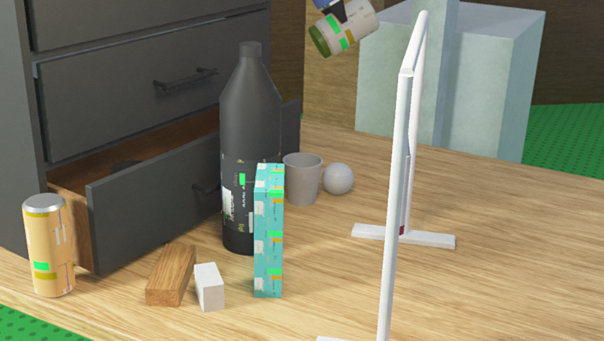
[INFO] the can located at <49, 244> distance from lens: 36 inches
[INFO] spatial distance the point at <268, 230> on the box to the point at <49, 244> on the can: 11.1 inches
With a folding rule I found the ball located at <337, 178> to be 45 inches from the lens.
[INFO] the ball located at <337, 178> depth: 45 inches
